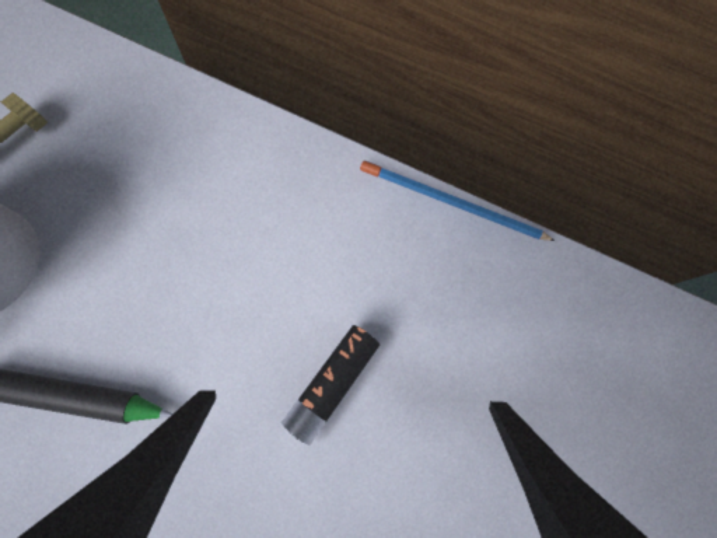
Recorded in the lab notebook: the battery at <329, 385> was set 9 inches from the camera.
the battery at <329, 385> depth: 9 inches
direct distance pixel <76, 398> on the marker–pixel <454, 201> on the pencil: 10 inches
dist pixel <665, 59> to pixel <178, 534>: 25 inches
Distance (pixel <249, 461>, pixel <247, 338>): 3 inches
